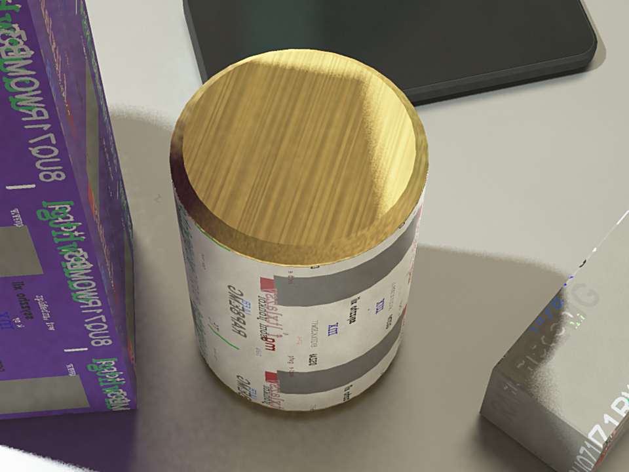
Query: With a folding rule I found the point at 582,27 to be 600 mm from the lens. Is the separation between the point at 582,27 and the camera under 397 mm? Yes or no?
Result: no
